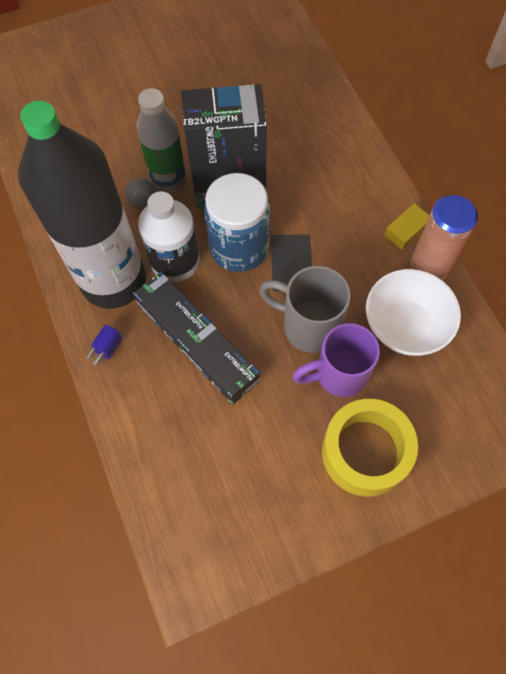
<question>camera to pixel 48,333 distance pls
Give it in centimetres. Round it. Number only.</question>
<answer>158</answer>
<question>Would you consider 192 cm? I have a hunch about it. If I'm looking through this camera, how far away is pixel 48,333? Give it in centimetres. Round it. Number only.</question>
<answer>158</answer>
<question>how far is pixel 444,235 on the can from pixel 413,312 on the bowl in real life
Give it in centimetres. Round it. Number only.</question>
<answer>13</answer>
